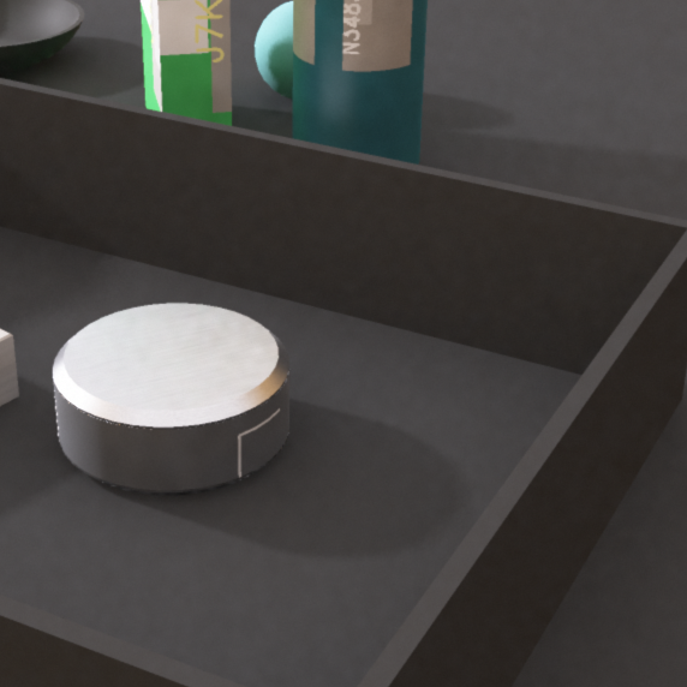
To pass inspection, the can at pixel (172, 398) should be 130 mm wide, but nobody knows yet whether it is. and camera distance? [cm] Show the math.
Actual span ≈ 8.1 cm
Edges: (55, 399), (288, 399)
Span in the image = 288 - 55 = 233 px
Focal length ≈ 1510 px
Depth = focal length * actual span / span in the image = 1510 * 8.1 / 233 = 52.5 cm
